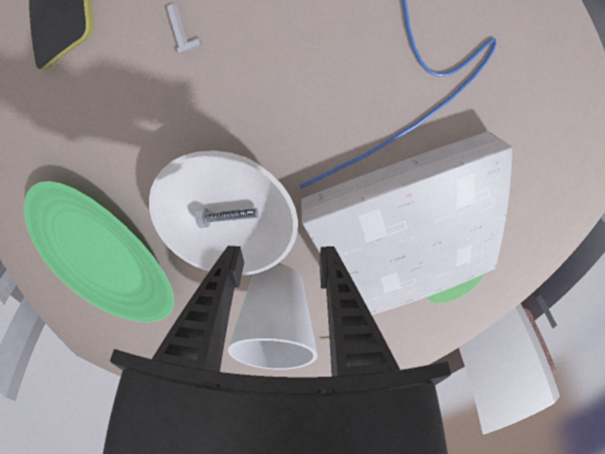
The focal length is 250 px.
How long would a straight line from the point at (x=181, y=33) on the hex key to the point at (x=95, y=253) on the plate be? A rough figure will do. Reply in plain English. The point at (x=181, y=33) on the hex key and the point at (x=95, y=253) on the plate are 10 inches apart.
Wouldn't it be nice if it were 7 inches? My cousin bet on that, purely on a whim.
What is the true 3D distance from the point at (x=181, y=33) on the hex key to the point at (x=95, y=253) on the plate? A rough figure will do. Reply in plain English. The direct distance between the point at (x=181, y=33) on the hex key and the point at (x=95, y=253) on the plate works out to 10 inches.
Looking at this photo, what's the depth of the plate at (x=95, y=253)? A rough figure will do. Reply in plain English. The camera is separated from the plate at (x=95, y=253) by 9 inches.
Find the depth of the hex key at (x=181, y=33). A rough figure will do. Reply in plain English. Seen from the camera, the hex key at (x=181, y=33) lies at a depth of 4 inches.
